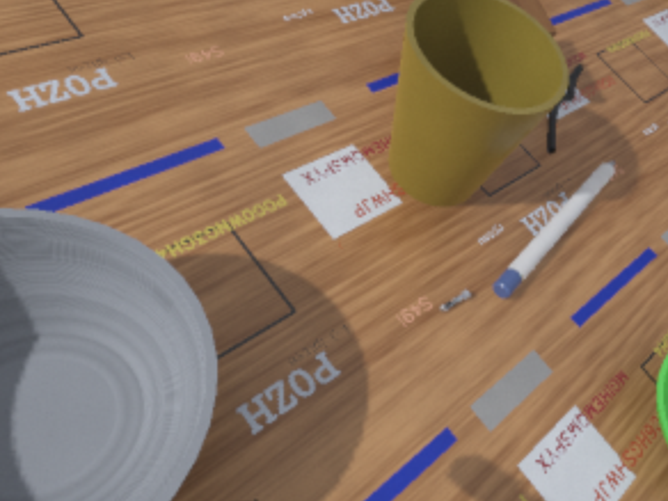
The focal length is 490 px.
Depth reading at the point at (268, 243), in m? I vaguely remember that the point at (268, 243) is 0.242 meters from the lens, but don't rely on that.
0.231 meters.
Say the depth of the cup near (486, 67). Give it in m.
0.242 meters.
